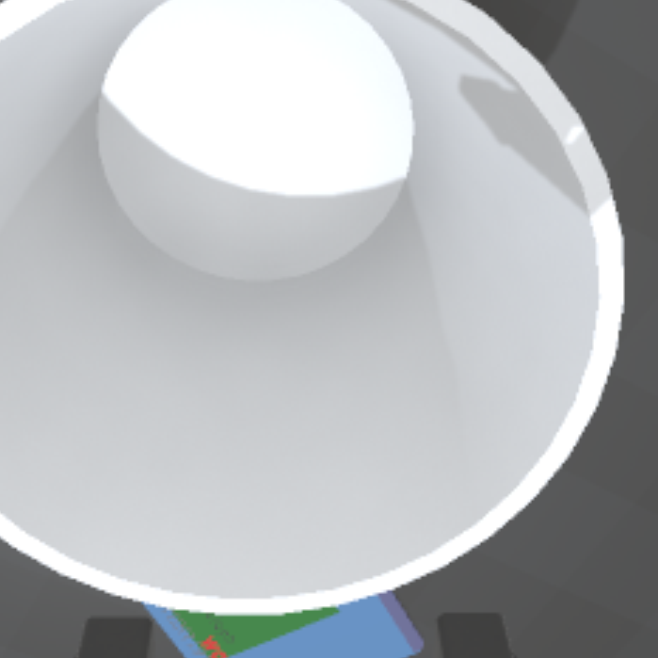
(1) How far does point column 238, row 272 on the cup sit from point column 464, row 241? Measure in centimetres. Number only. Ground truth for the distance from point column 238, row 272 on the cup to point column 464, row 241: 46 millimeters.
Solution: 4.6
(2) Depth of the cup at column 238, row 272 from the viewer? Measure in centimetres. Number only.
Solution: 17.4
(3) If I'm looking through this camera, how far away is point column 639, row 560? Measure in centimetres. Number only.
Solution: 21.4
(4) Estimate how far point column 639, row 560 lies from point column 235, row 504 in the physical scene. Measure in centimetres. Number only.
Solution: 11.1
